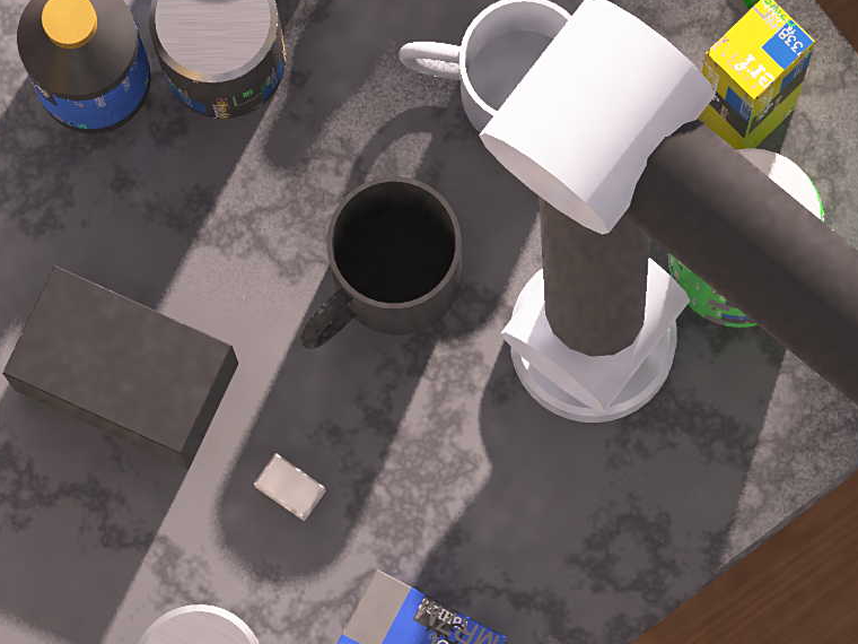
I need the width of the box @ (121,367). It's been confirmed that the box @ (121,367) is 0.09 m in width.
0.09 m.
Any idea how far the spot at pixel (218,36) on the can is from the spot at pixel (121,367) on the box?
0.24 m.
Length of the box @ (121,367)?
0.14 m.
